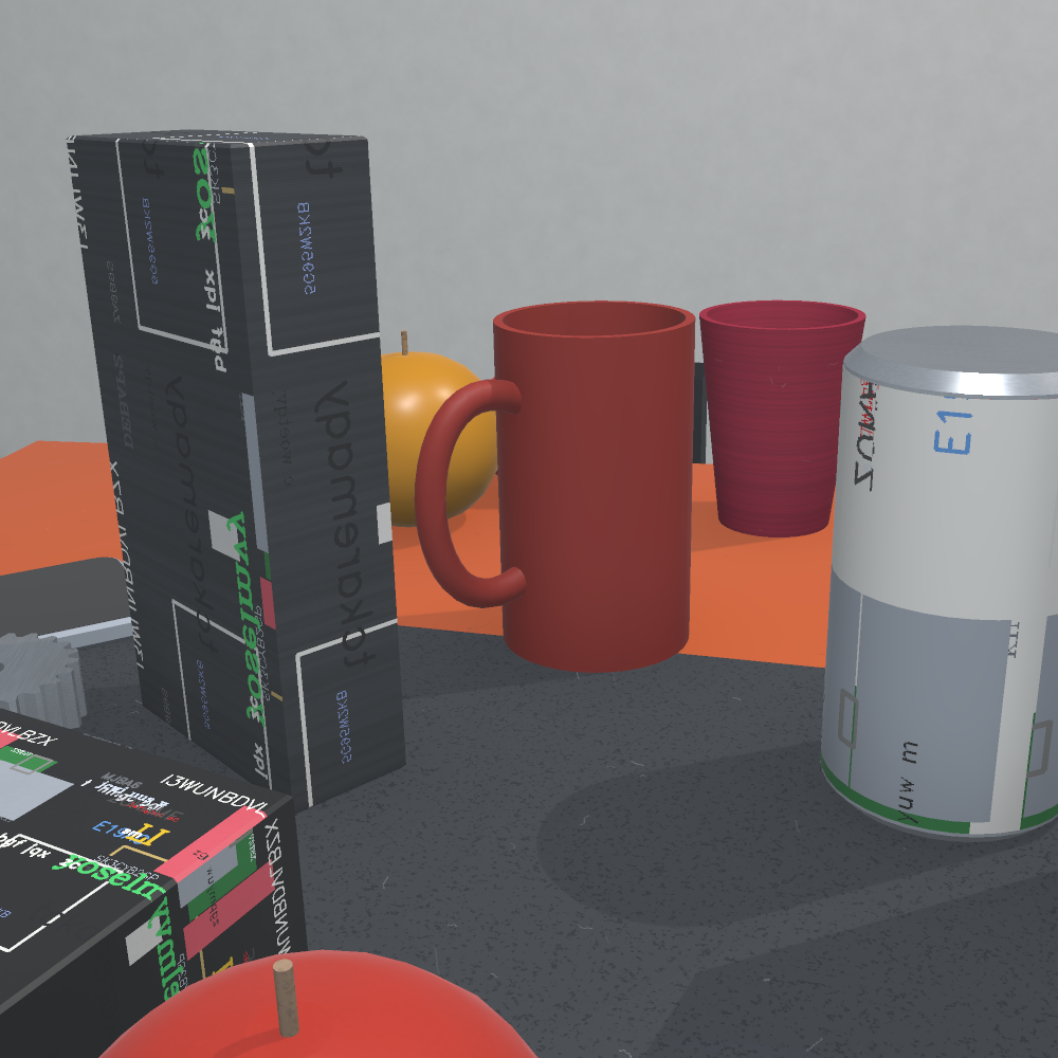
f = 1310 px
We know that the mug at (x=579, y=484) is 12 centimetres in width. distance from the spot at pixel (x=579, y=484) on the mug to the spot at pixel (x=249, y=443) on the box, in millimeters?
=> 161
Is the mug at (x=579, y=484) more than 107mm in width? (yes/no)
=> yes
